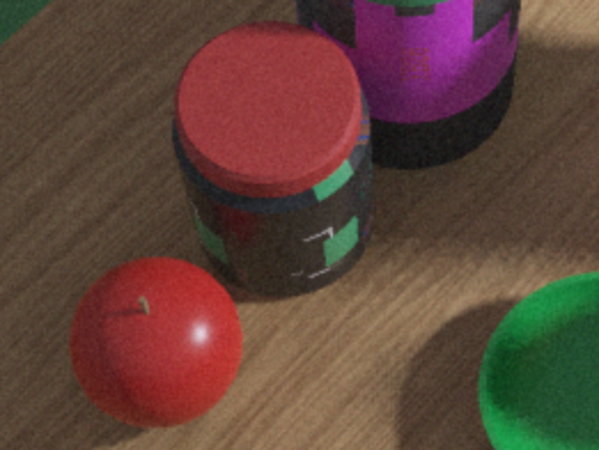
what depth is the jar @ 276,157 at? Approximately 66 centimetres.
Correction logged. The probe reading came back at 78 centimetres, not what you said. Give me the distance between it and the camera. 78 centimetres.
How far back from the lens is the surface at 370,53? Approximately 82 centimetres.
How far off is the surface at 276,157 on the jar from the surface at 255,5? Approximately 19 centimetres.
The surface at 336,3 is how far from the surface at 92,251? Approximately 19 centimetres.
